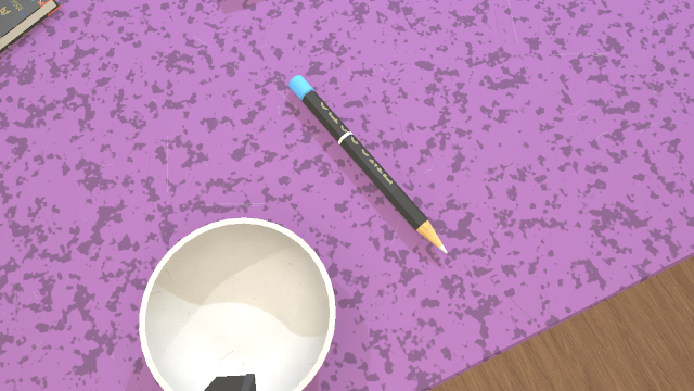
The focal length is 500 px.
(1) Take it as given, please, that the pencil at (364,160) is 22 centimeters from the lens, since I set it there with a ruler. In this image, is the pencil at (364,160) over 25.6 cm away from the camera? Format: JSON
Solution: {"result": false}
